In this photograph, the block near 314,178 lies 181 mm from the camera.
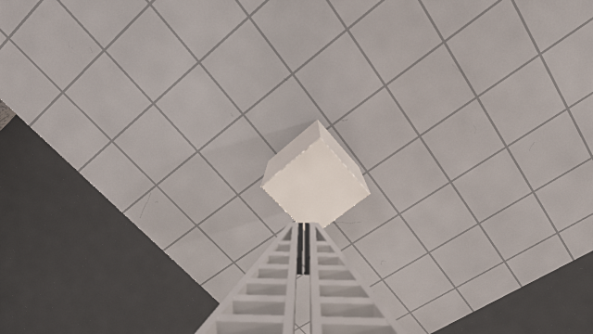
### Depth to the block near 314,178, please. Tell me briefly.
181 mm from the camera.

